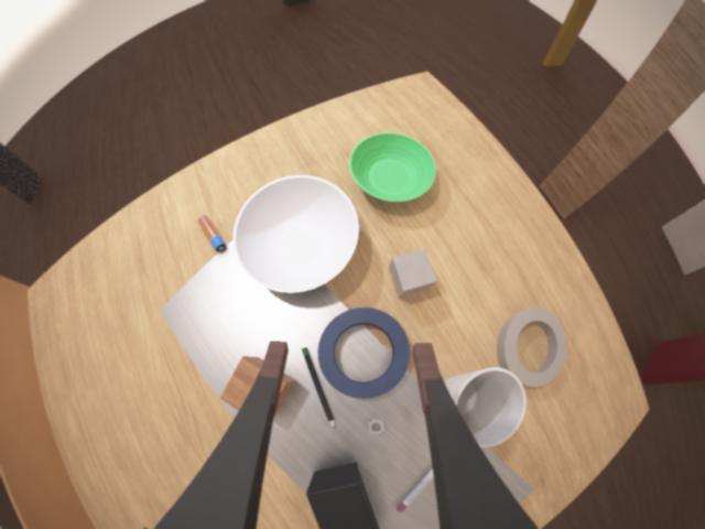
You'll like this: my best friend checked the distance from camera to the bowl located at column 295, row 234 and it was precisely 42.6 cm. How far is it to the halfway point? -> 21.3 cm
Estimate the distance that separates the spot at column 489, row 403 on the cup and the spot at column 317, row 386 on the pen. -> 22 cm
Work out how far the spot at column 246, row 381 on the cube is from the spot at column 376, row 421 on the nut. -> 16.8 cm
